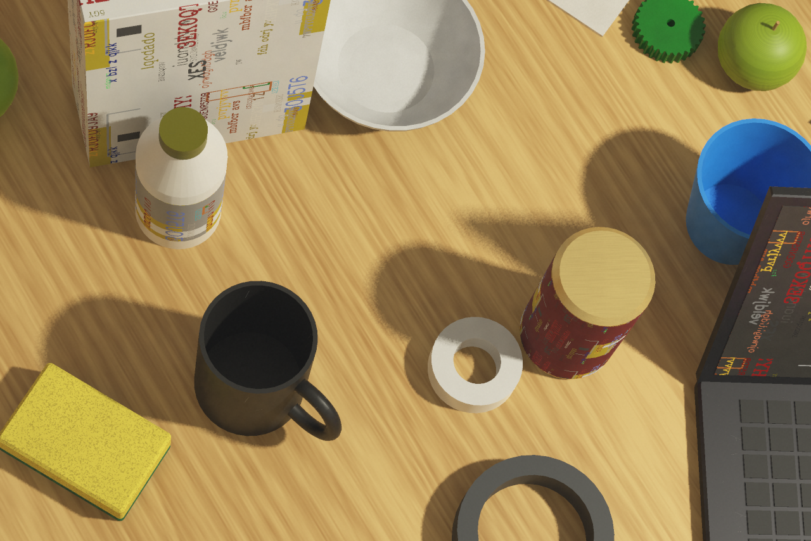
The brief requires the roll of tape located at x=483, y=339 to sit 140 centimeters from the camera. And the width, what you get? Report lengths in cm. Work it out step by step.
Distance from the camera ≈ 137.4 cm
Edges: (435, 341), (514, 388)
Size in the image = √((514 − 435)² + (388 − 341)²) = 92 px
Focal length ≈ 2080 px
Actual size = distance from the camera × size in the image / focal length = 137.4 × 92 / 2080 = 6.1 cm
